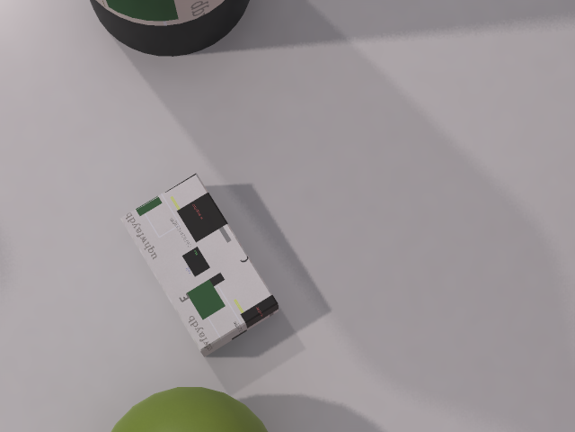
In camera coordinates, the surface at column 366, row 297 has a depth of 53.8cm.
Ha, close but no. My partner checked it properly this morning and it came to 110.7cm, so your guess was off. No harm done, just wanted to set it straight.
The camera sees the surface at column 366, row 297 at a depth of 110.7cm.
